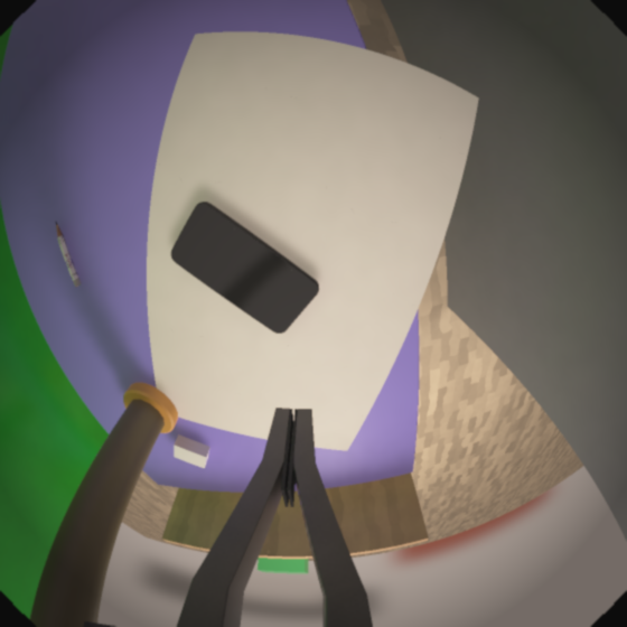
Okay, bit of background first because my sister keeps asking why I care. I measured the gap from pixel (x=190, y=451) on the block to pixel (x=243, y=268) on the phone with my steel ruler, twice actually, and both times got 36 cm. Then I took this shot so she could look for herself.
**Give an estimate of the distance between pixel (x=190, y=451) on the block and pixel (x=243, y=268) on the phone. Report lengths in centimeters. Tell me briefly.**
From pixel (x=190, y=451) on the block to pixel (x=243, y=268) on the phone it is 36 cm.

